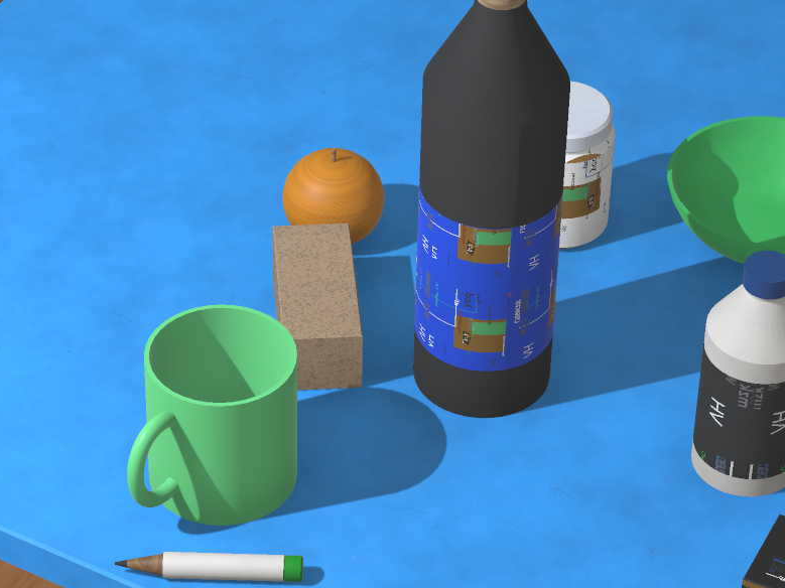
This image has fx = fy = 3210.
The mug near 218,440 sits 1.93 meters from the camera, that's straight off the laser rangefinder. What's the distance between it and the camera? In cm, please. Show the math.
Distance from the camera ~ 193.0 cm (your figure)
There's nothing to calculate: the depth is 193.0 cm.
